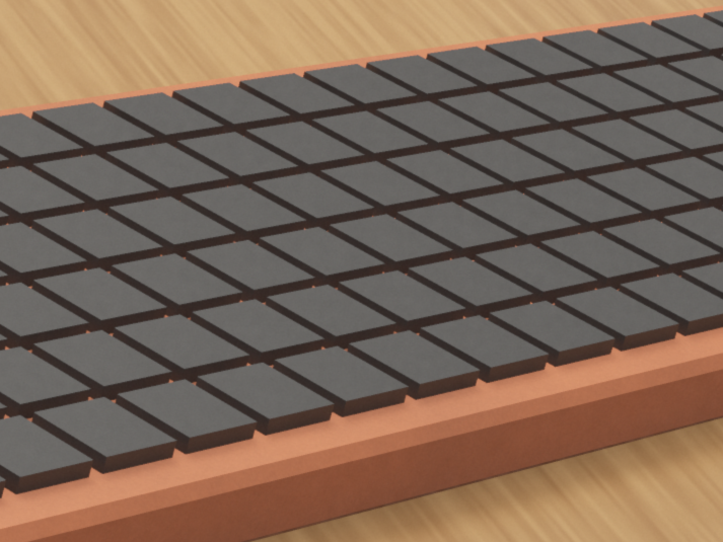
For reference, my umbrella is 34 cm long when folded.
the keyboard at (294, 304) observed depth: 78 cm
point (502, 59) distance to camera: 93 cm
